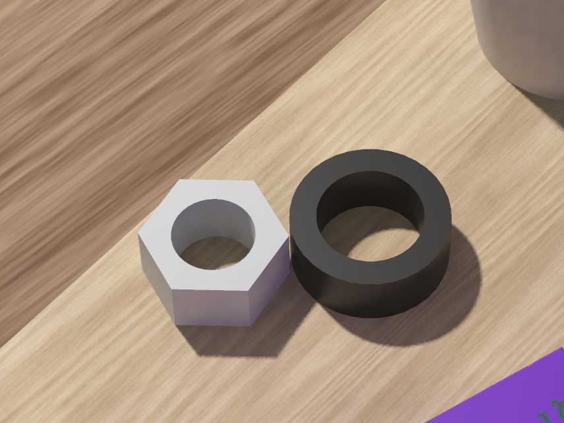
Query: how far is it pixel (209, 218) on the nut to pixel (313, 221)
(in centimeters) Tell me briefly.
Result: Roughly 3.3 centimetres in a straight line.
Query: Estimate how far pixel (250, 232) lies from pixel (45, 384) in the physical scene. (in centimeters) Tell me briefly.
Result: ~7.6 centimetres
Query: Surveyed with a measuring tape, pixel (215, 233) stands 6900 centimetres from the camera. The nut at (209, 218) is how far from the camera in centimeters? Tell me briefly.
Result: 77.8 centimetres or so.
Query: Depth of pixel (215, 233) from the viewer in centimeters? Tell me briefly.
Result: It looks closer to 78.5 centimetres, so I'd double-check that 6900 centimetres.
